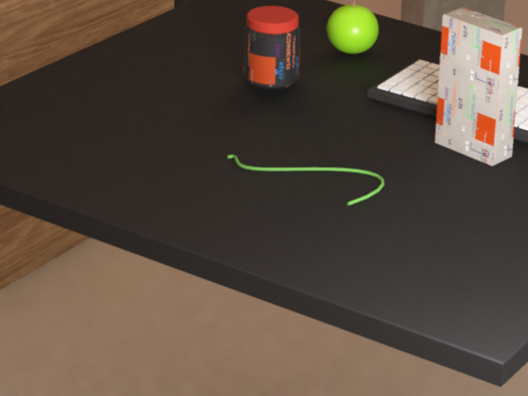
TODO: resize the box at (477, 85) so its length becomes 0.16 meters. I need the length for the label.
approximately 0.18 meters

